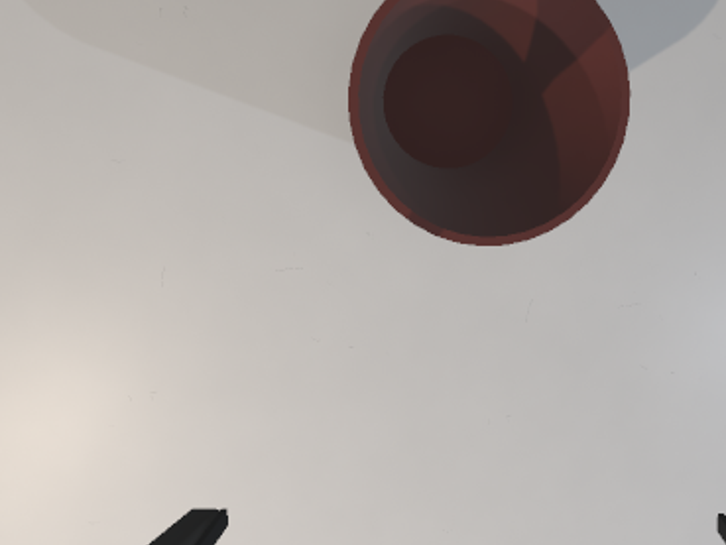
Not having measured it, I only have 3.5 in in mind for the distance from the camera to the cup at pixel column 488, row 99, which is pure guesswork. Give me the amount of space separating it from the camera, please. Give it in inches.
10.8 in
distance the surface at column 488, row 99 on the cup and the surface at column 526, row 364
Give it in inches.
5 in
